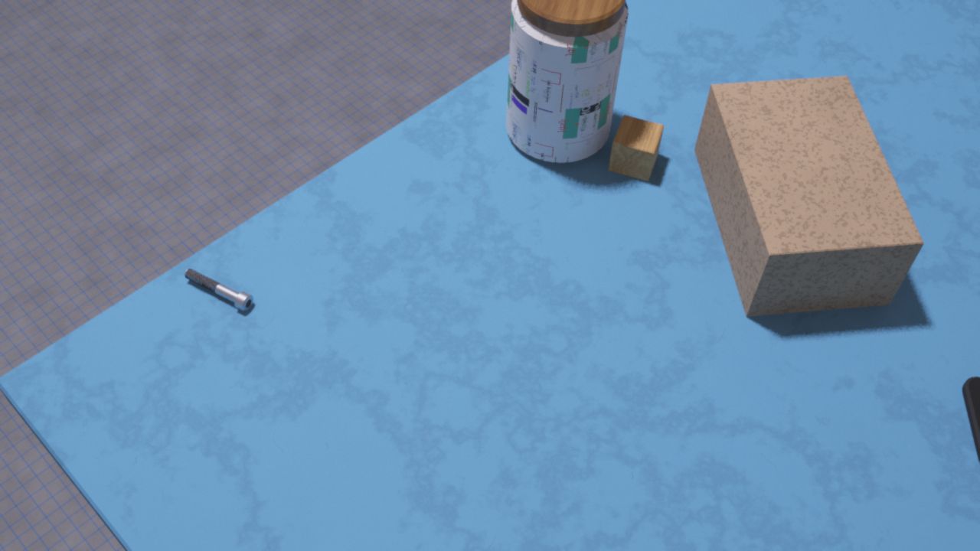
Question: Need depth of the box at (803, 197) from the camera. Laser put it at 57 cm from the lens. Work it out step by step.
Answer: Depth ≈ 57.0 cm (as stated)
Answer: 57.0 cm
